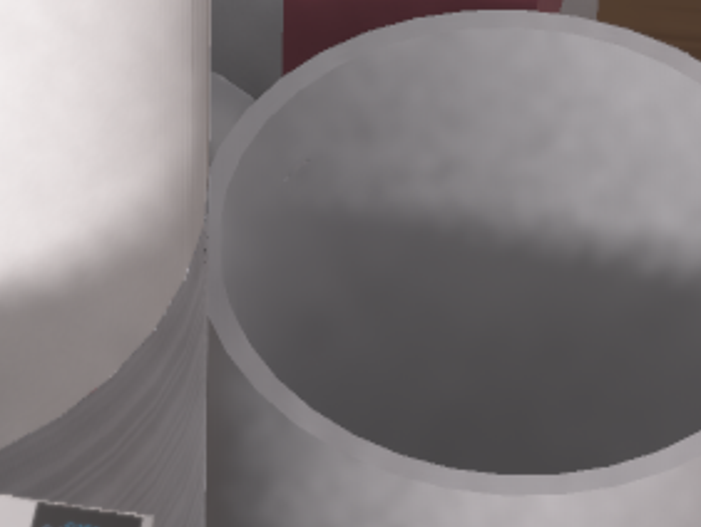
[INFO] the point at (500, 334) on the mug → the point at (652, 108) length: 5 cm
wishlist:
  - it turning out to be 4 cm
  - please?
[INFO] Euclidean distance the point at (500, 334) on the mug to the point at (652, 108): 5 cm
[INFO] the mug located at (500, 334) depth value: 76 cm
